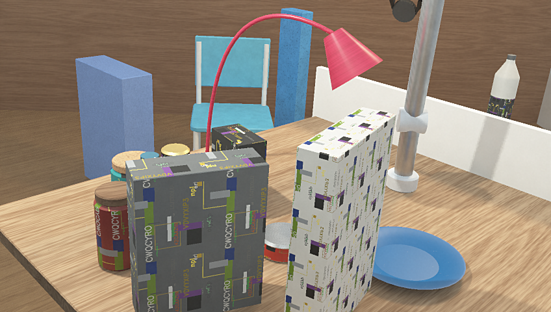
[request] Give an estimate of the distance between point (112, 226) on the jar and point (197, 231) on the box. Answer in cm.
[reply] 18.2 cm
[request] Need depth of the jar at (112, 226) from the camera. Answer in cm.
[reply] 85.6 cm
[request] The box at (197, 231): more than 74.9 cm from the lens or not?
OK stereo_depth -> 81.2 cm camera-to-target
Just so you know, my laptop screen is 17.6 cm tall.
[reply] yes
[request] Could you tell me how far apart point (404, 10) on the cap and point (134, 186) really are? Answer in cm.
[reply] 101.5 cm
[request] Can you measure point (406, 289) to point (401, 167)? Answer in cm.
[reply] 40.5 cm
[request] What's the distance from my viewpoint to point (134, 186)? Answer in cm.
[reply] 74.6 cm
